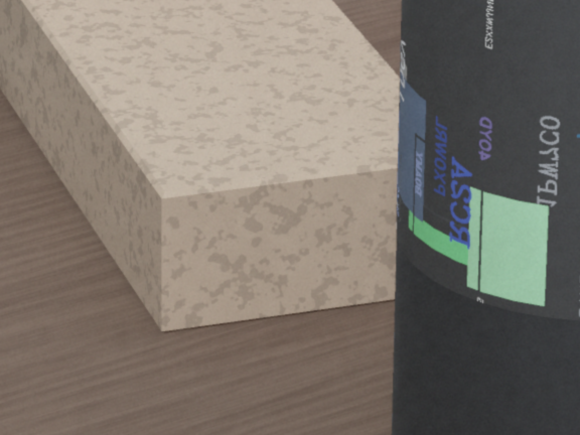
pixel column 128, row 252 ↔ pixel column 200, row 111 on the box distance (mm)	27
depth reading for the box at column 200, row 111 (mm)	750
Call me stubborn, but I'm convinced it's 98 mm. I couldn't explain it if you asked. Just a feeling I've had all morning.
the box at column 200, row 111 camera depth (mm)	750
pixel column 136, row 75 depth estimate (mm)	763
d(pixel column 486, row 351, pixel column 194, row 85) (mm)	120
